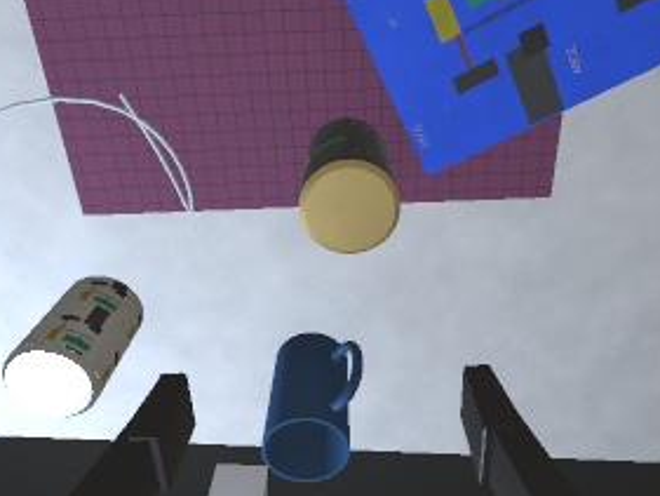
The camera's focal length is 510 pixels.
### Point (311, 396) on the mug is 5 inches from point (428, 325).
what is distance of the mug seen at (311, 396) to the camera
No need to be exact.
roughly 15 inches

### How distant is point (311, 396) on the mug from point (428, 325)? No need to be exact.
5 inches

